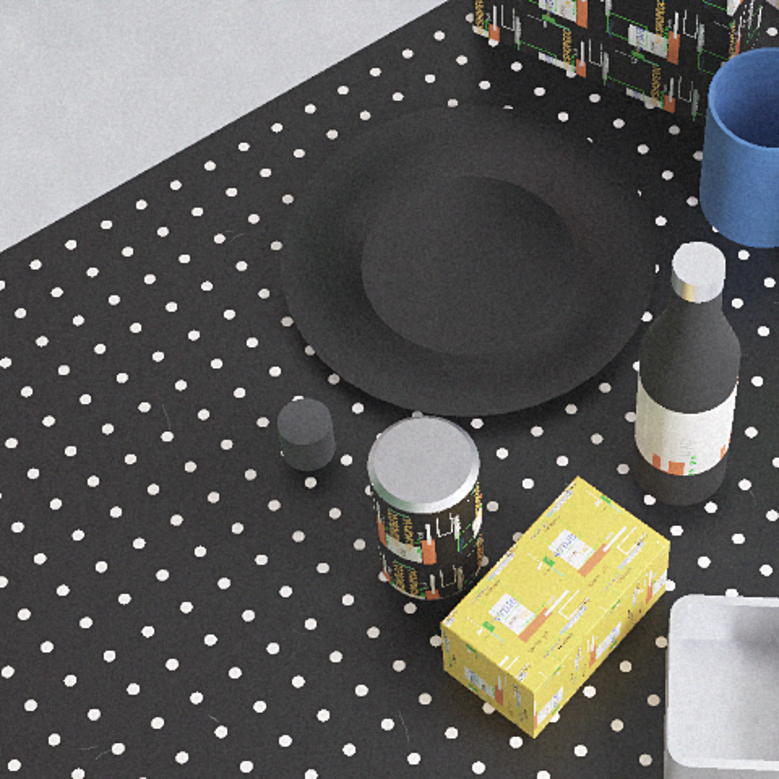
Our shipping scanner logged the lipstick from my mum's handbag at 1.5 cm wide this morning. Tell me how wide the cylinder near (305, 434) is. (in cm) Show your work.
Distance ≈ 155.7 cm
Edge pixels: (279, 439), (331, 430)
Size in the image = √((331 − 279)² + (439 − 430)²) = 53 px
Focal length ≈ 2460 px
Real size = distance × size in the image ÷ focal length = 155.7 × 53 ÷ 2460 = 3.4 cm
